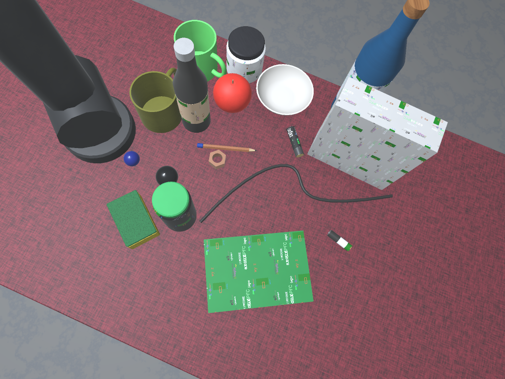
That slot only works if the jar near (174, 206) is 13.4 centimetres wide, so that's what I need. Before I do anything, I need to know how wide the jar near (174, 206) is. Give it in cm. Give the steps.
Depth ~ 55.7 cm
Edges: (161, 218), (189, 194)
Size in the image = sqrt((189 - 161)**2 + (218 - 194)**2) = 37 px
Focal length ~ 350 px
Actual size = depth * size in the image / focal length = 55.7 * 37 / 350 = 5.9 cm
